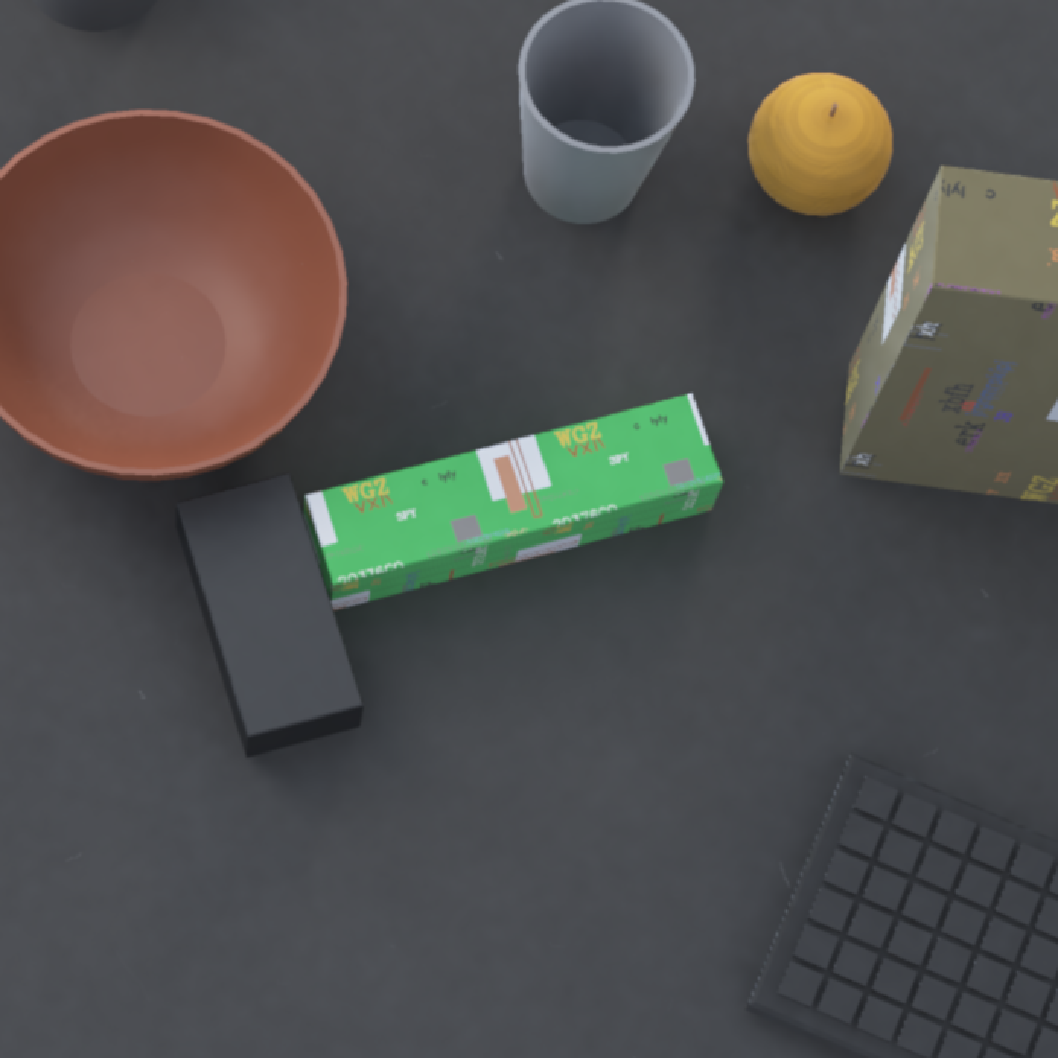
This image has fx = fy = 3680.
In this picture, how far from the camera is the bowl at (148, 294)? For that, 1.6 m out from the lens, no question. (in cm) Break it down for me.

Depth ≈ 160.0 cm (as stated)
There's nothing to calculate: the depth is 160.0 cm.
